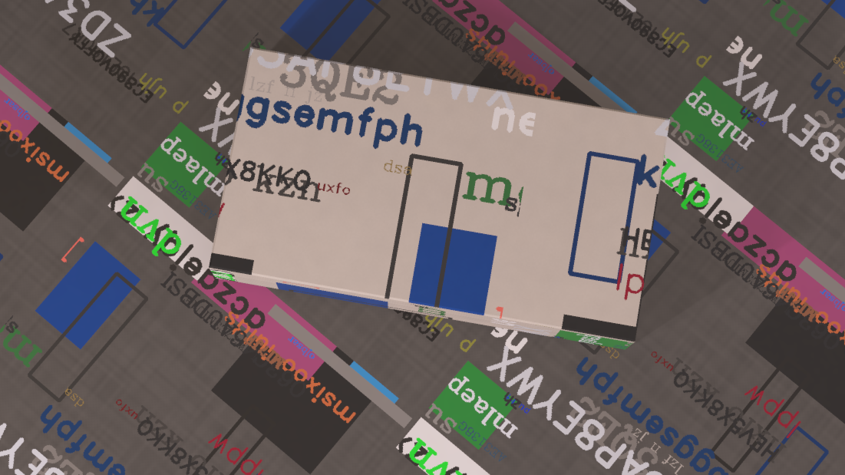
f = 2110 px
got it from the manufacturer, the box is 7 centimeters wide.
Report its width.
7 centimeters wide.
